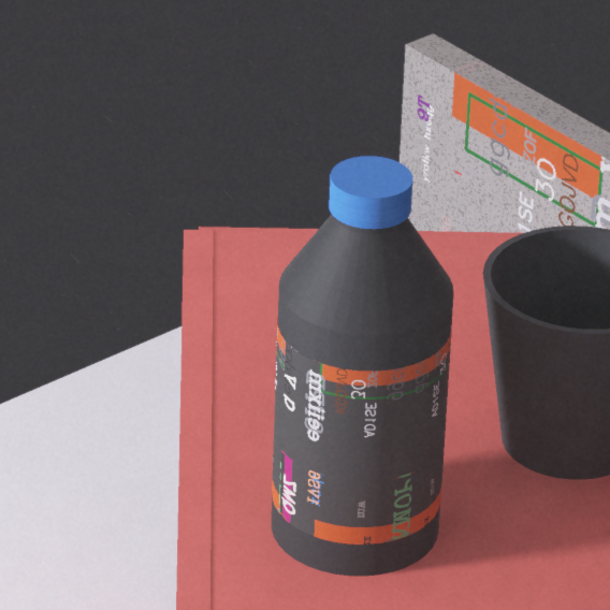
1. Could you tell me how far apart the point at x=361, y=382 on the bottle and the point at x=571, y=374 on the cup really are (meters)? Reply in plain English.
Roughly 0.11 m in a straight line.
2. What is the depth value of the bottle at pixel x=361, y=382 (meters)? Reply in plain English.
About 1.34 m.
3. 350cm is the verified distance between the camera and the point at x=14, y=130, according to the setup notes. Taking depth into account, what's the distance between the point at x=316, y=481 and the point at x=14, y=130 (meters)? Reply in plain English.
Straight line: 2.17 m.
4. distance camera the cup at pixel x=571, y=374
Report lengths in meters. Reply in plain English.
1.4 m.
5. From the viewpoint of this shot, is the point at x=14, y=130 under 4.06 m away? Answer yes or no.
Yes
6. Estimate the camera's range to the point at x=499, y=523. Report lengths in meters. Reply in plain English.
The camera is 1.41 m from the point at x=499, y=523.
